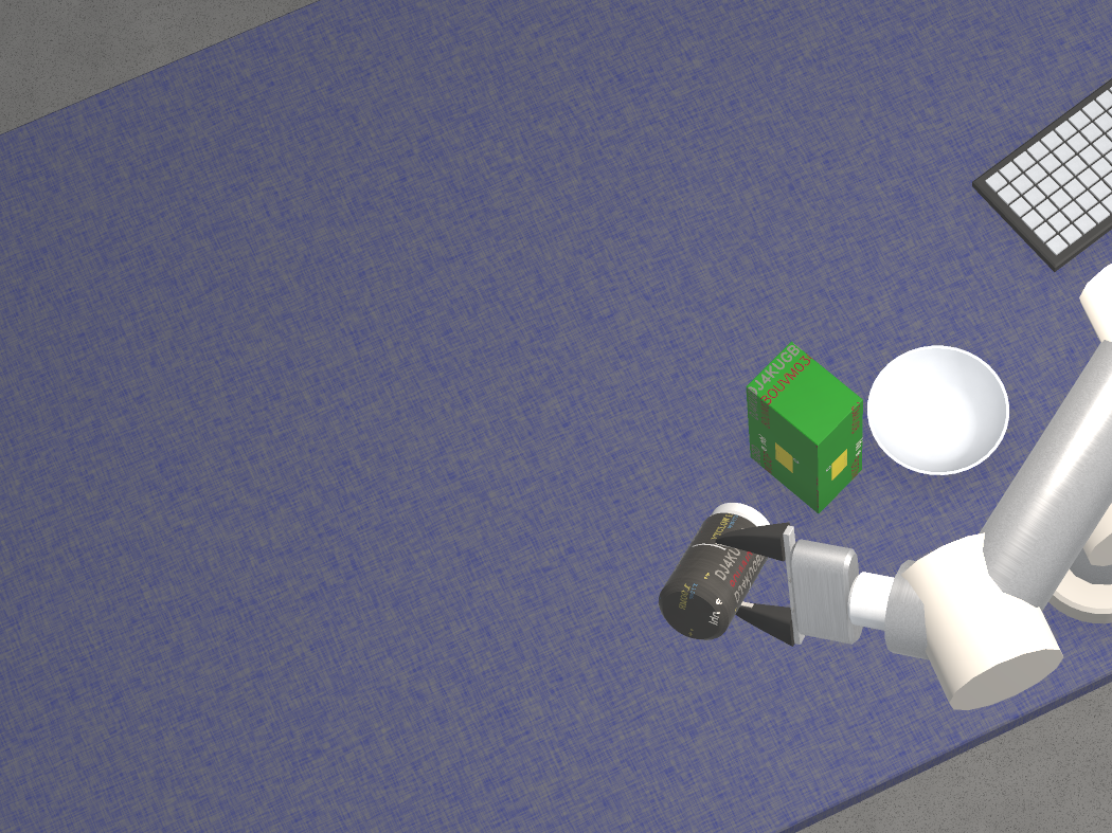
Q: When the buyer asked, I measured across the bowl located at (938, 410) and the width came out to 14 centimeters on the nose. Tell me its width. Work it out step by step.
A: Physical size = 14.0 cm, as given
So the width is 14.0 cm.
